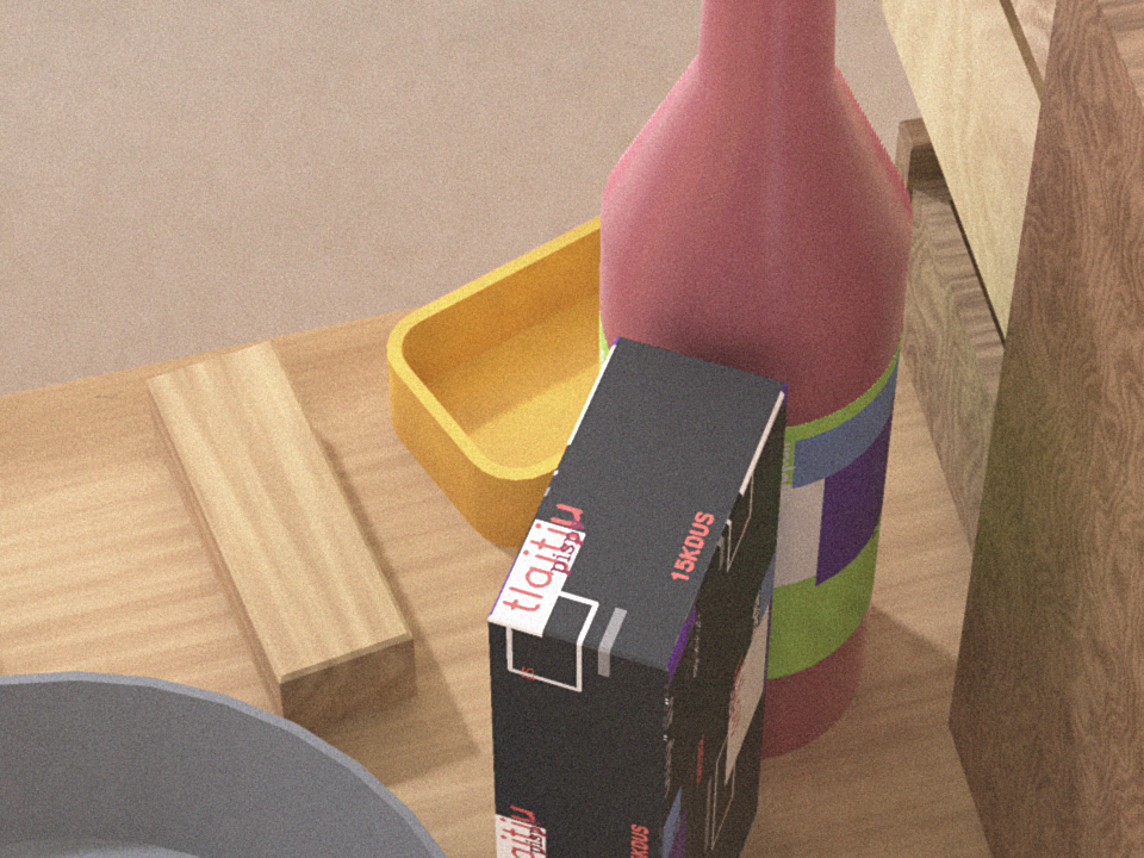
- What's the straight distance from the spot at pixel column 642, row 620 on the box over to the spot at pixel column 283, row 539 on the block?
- ~23.3cm.
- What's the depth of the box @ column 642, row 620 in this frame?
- ~77.1cm.
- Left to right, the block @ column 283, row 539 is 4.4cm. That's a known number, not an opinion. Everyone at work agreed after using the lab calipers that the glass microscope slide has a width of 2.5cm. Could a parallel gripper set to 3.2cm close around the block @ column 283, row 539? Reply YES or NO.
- NO.
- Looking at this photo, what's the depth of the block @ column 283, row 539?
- ~97.9cm.
